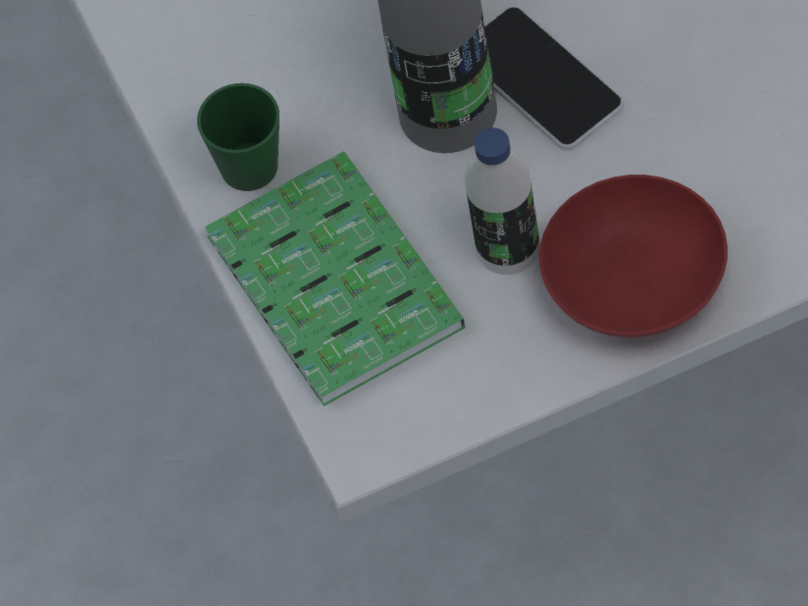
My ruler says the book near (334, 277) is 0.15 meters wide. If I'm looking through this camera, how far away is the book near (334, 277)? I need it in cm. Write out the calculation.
Actual span = 15.0 cm (as stated)
Opposite edges: (267, 324), (401, 232)
Apparent span = sqrt((401 - 267)^2 + (324 - 232)^2) = 163 px
Focal length ≈ 5680 px
Depth = focal length * actual span / apparent span = 5680 * 15.0 / 163 = 522.7 cm
